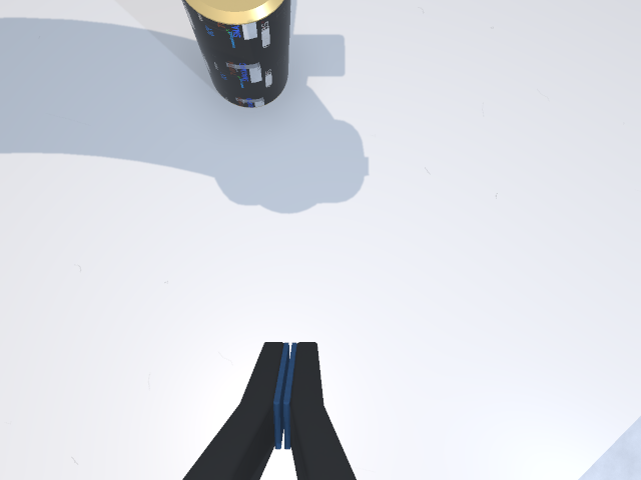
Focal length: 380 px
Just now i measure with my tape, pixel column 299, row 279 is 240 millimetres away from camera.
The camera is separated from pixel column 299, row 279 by 240 millimetres.
